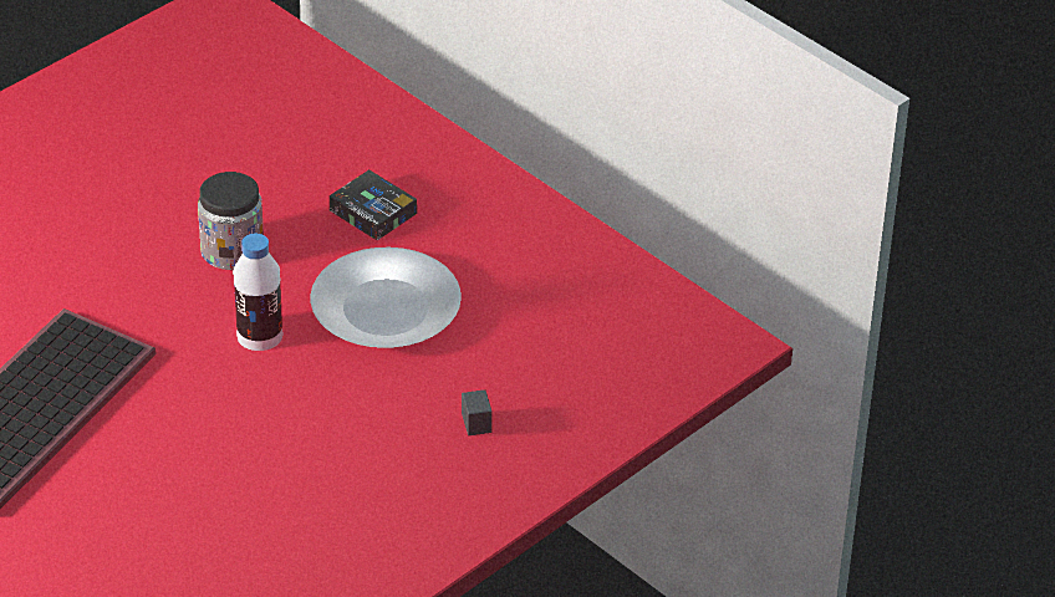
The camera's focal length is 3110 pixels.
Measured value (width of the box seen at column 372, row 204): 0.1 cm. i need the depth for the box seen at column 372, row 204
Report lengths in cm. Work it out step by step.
0.1 cm can't be right, so I'll go by the picture.
Real size ≈ 8.7 cm
Opposite edges: (343, 186), (402, 223)
Size in the image = √((402 - 343)² + (223 - 186)²) = 70 px
Distance from the camera = focal length · real size / size in the image = 3110 · 8.7 / 70 = 386.5 cm
